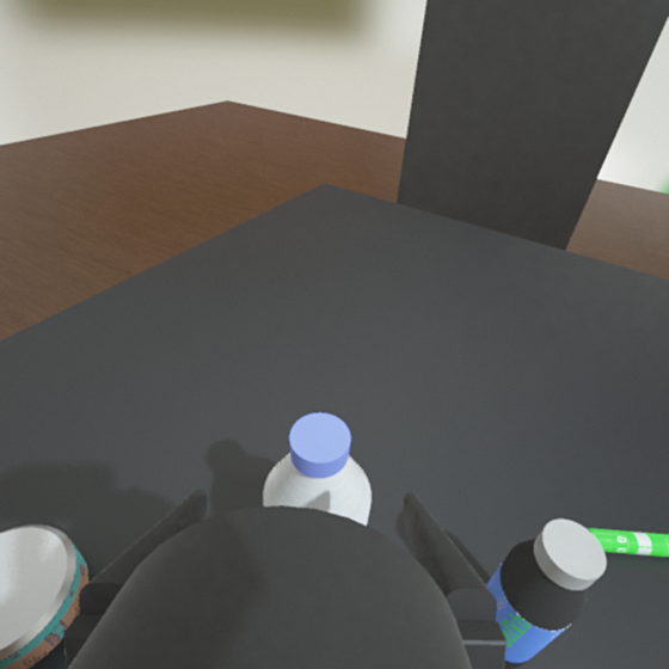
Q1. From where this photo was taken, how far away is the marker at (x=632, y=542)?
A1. about 331 millimeters

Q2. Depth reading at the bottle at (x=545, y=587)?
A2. about 218 millimeters

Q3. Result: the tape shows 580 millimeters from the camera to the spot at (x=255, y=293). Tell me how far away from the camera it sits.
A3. 580 millimeters

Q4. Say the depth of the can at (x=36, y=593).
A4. about 257 millimeters

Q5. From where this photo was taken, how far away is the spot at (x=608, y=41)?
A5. about 1357 millimeters

